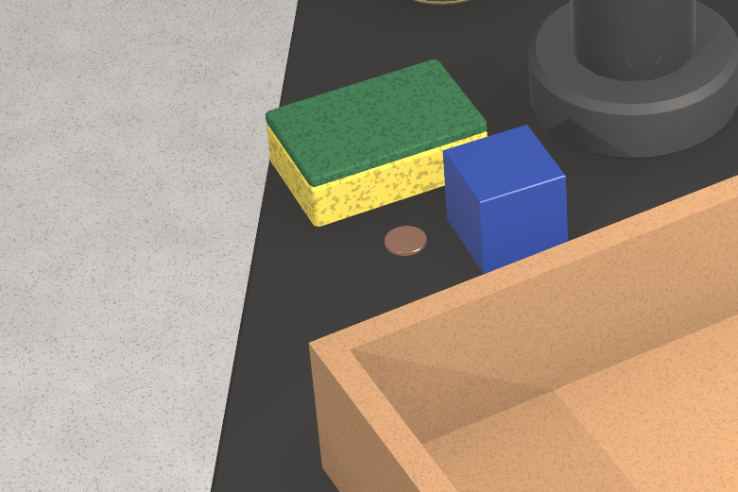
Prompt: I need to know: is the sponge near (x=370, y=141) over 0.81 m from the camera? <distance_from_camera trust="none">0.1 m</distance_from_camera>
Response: yes

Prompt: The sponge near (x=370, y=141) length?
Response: approximately 0.1 m

